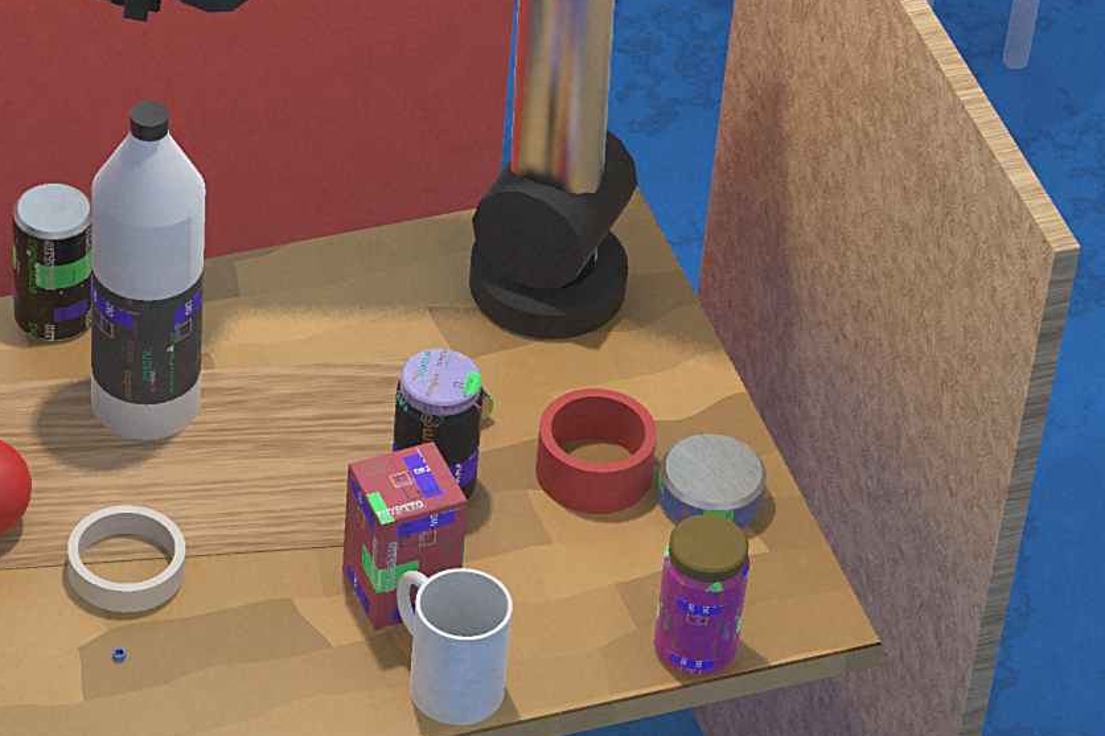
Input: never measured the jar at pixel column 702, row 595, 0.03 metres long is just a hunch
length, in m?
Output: 0.13 metres end to end.
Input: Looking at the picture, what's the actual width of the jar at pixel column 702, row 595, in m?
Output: 0.06 metres wide.
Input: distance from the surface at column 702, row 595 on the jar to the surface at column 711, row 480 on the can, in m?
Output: Just about 0.19 metres.
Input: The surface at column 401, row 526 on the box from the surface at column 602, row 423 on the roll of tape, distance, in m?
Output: My estimate is 0.29 metres.
